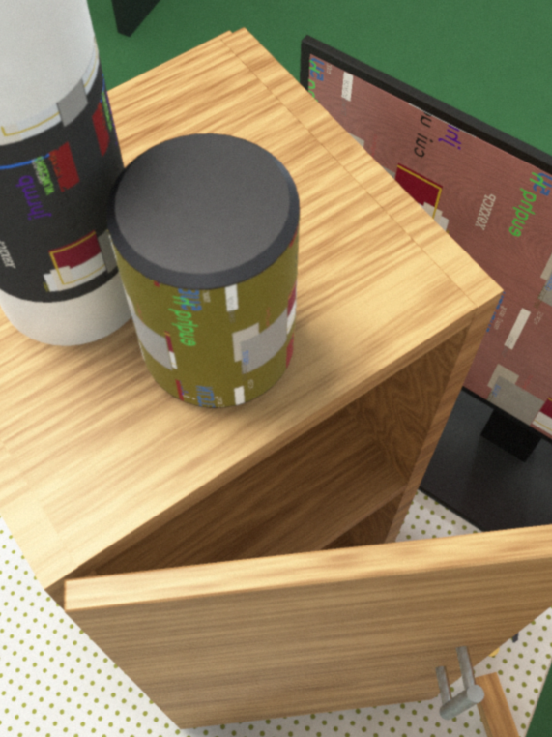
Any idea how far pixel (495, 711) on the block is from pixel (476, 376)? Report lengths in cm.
Around 31.4cm, point to point.

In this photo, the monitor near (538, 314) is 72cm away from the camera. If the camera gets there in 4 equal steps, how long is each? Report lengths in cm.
It works out to 18cm.

